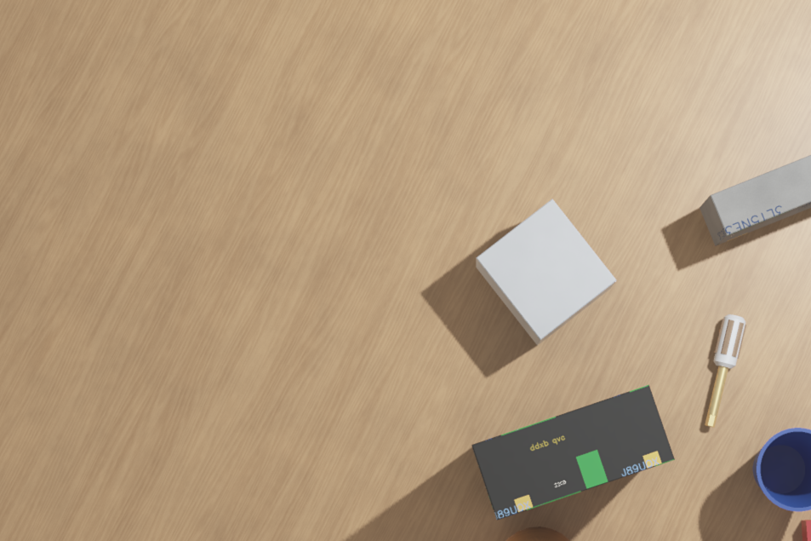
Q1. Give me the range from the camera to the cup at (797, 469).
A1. 1.8 meters

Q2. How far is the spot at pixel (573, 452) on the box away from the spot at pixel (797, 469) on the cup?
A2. 0.29 meters

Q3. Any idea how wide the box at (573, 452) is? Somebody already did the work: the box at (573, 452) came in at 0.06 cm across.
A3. Roughly 0.06 meters. The 0.06 cm figure must have the wrong number or unit.

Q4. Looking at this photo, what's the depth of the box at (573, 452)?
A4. 1.59 meters

